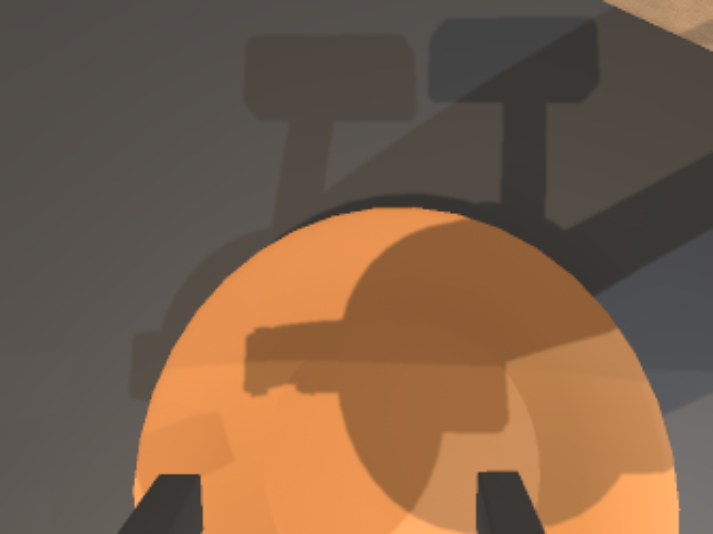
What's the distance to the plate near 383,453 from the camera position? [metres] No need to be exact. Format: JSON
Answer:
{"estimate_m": 0.18}
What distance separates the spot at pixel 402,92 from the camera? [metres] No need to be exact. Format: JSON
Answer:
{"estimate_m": 0.2}
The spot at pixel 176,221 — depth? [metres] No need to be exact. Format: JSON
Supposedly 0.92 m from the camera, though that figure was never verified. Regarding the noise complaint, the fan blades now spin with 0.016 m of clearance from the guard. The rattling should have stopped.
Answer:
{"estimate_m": 0.21}
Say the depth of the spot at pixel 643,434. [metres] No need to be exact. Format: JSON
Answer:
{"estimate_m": 0.15}
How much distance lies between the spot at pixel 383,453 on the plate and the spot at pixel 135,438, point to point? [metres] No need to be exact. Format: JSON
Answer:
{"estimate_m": 0.09}
